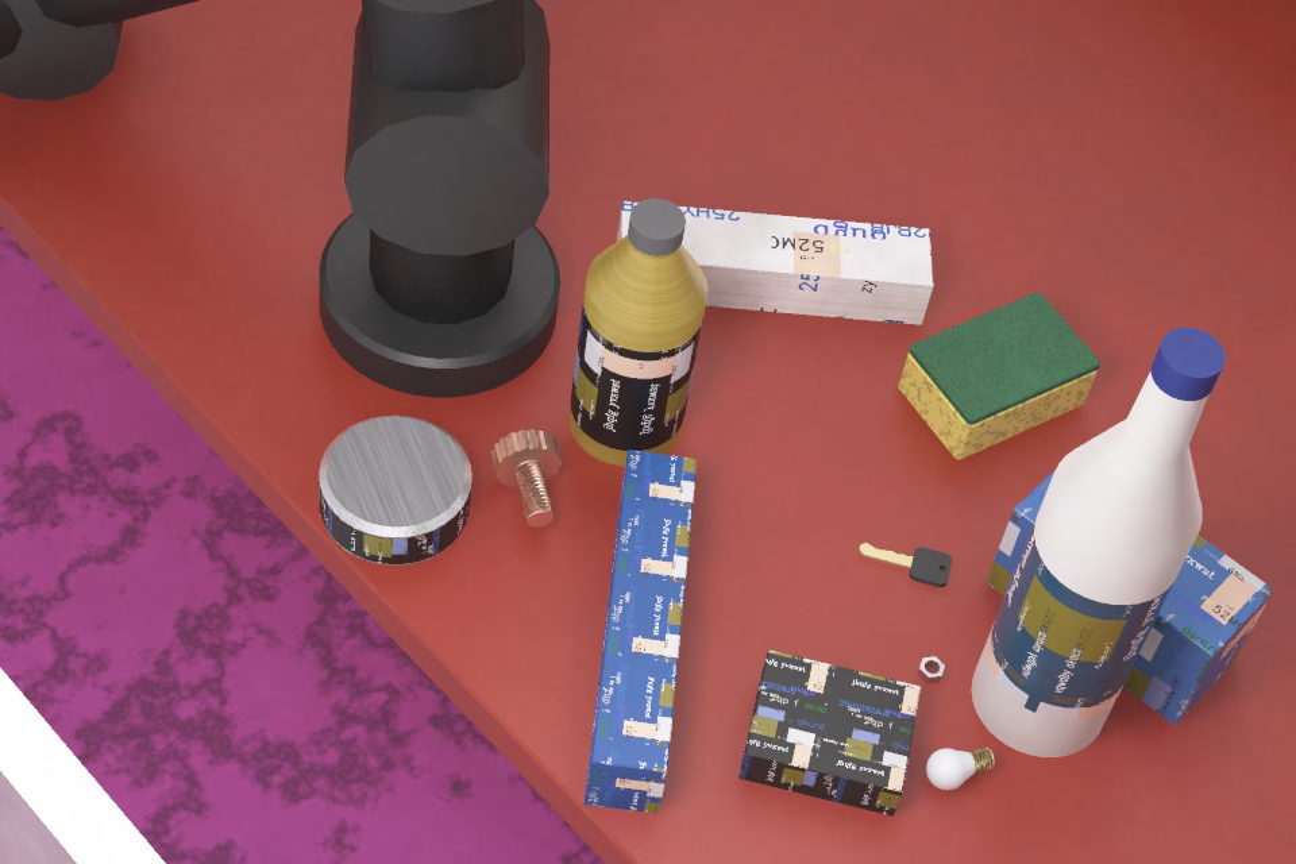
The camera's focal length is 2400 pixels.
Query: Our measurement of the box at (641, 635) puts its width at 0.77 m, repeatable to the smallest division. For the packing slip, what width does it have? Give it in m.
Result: I think there's been a mix-up: it looks like 0.04 m, not 0.77 m.
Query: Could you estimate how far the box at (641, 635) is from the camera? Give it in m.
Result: 1.277 m
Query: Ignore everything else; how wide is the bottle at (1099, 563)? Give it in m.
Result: 0.074 m
